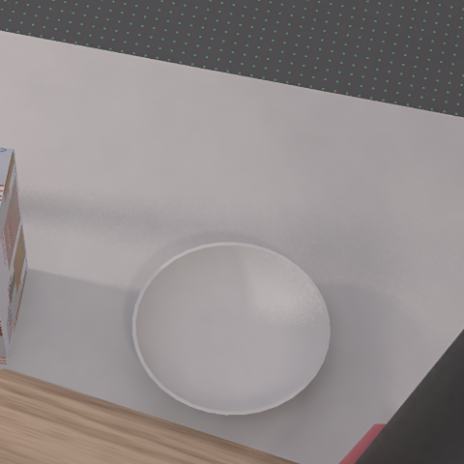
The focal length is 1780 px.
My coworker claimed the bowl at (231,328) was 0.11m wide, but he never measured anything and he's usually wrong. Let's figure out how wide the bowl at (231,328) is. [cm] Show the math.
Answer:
Distance ≈ 141.8 cm
Edges: (132, 329), (330, 329)
Size in the image = 330 - 132 = 198 px
Actual size = distance × size in the image / focal length = 141.8 × 198 / 1780 = 15.8 cm
